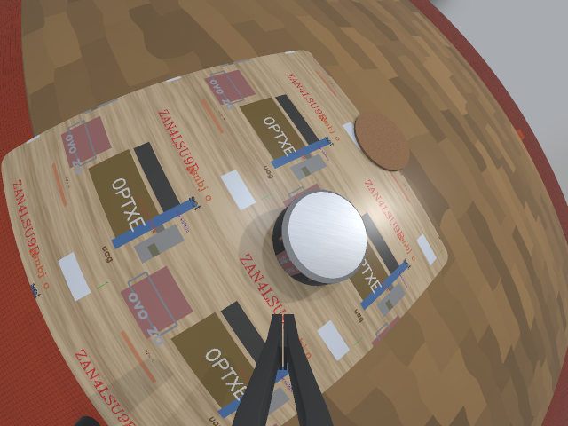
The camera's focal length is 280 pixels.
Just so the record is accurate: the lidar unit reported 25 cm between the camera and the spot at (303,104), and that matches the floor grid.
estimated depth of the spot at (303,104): 25 cm
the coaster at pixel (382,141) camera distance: 27 cm
